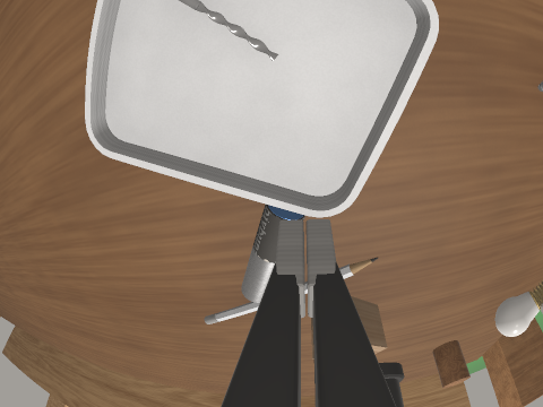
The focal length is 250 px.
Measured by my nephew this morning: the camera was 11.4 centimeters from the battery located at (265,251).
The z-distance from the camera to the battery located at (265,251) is 11.4 centimeters.
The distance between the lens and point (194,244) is 14.1 centimeters.
